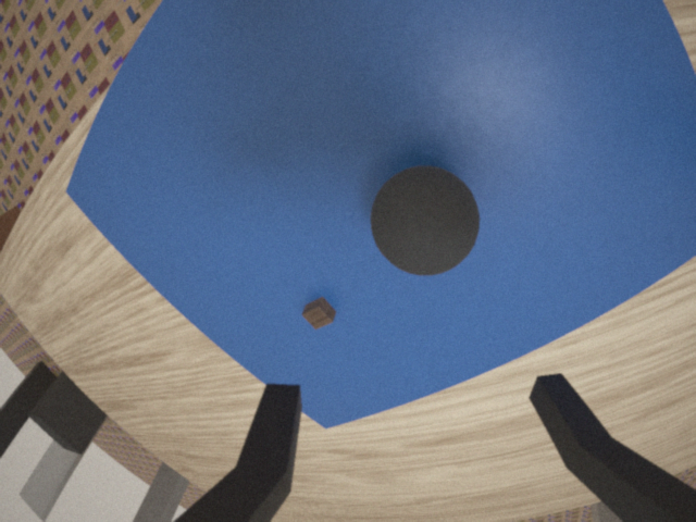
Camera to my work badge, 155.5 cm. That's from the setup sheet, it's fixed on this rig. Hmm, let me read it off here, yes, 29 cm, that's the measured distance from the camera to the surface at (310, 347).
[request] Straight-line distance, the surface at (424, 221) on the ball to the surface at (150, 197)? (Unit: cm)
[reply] 20.4 cm.
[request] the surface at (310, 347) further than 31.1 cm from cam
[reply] No.
